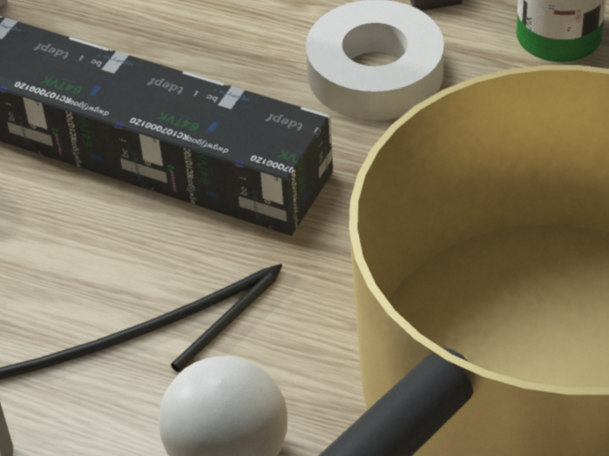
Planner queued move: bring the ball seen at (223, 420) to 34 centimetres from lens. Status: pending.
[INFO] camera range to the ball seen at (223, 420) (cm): 64.7
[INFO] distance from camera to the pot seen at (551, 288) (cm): 73.8
